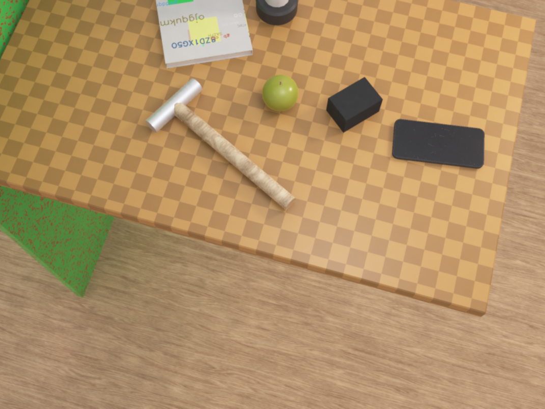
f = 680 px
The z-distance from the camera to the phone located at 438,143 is 113.2 cm.
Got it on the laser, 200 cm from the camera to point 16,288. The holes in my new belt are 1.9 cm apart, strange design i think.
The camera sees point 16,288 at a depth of 200 cm.
